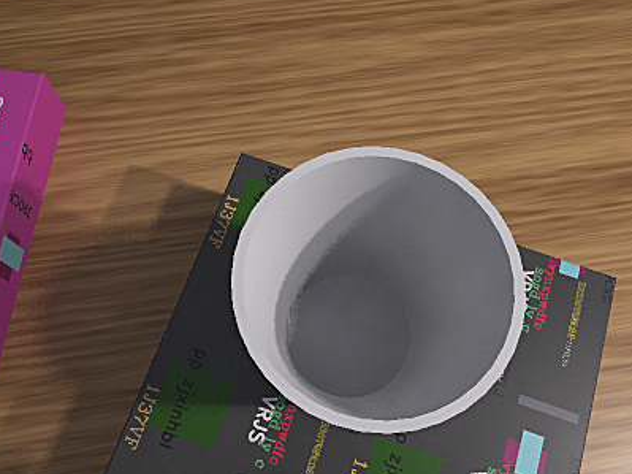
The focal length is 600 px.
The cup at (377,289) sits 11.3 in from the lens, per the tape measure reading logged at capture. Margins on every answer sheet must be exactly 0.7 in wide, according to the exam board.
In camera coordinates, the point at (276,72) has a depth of 16 in.
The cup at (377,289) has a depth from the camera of 11.3 in.
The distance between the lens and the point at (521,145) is 15.7 in.
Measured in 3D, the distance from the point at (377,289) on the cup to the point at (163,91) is 8.2 in.
